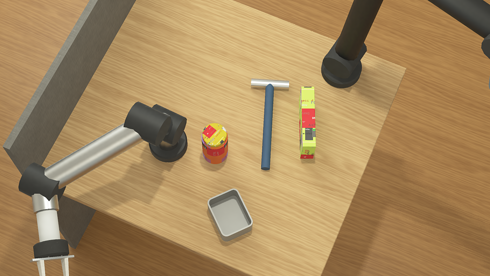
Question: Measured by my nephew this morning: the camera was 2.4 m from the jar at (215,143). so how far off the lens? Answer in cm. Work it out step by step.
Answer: Depth ≈ 240.0 cm (given)
So the depth is 240.0 cm.
